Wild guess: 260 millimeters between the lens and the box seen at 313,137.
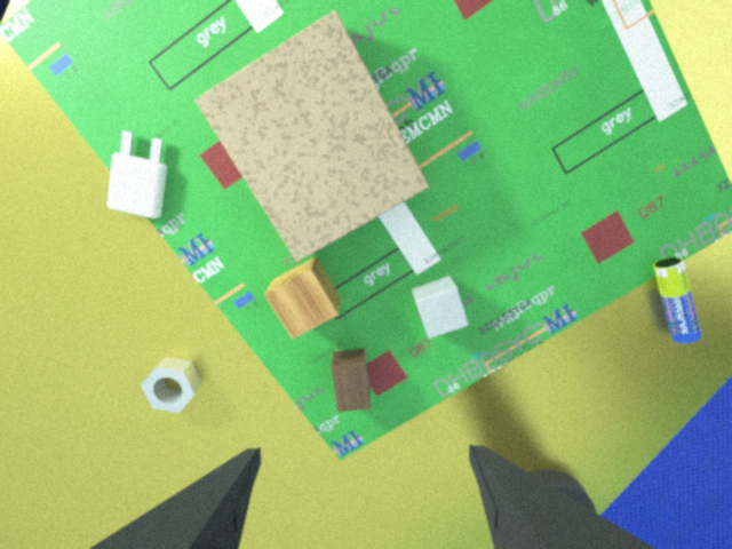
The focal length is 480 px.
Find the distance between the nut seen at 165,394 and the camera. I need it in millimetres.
about 414 millimeters
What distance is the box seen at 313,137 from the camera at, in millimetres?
about 325 millimeters
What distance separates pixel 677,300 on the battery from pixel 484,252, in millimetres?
about 158 millimeters
